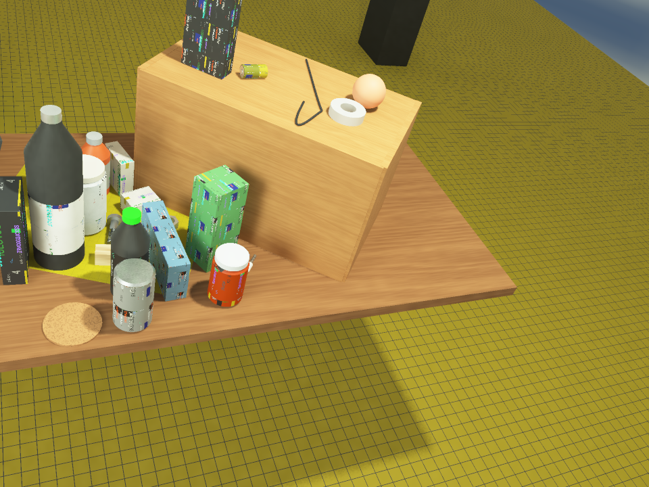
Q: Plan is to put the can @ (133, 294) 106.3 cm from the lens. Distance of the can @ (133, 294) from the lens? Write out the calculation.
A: Real size: about 6.4 cm
Edges: (112, 294), (153, 296)
Size in the image = sqrt((153 - 112)^2 + (296 - 294)^2) = 41 px
Focal length: about 620 px
Depth = focal length * real size / size in the image = 620 * 6.4 / 41 = 96.8 cm
